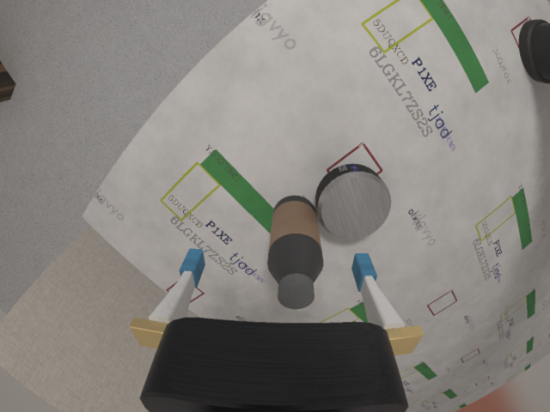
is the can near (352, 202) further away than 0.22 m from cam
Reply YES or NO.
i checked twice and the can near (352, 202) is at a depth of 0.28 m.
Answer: YES
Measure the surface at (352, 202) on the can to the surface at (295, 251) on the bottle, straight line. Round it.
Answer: 0.09 m
